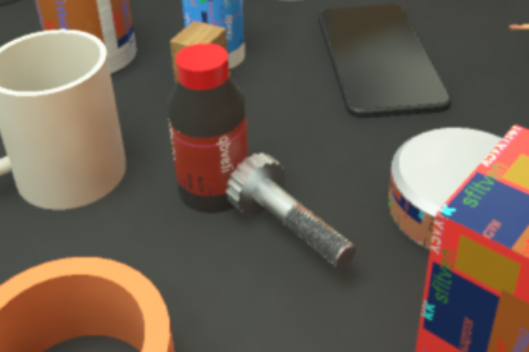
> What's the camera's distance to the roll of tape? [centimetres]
The roll of tape sits about 36.6 cm away.
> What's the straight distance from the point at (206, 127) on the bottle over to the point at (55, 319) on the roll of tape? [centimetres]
13.1 cm or so.
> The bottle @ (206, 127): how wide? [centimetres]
I'd put it at 4.4 cm.
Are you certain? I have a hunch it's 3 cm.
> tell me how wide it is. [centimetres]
Around 4.4 cm across.
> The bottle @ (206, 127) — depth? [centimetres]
Close to 40.9 cm.
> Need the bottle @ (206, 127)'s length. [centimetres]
It comes to about 10.8 cm.
